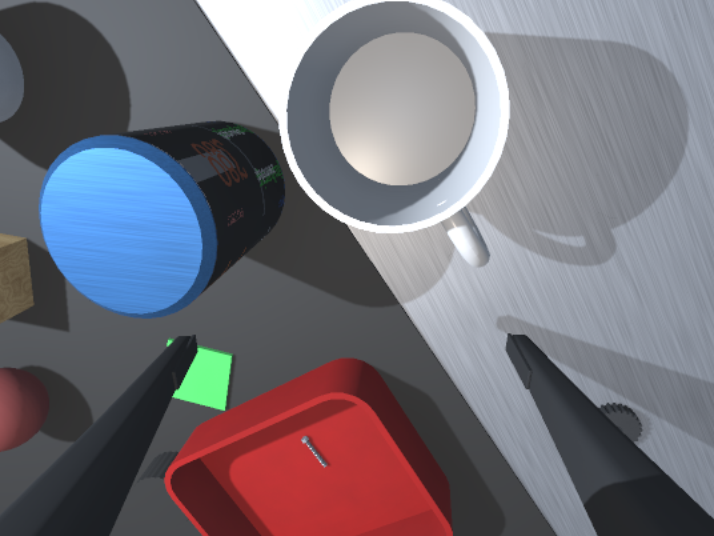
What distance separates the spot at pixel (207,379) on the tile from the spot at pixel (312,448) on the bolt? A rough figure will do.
3 inches
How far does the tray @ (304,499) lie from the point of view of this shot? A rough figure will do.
14 inches
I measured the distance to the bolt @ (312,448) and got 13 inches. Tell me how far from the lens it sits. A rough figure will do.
13 inches
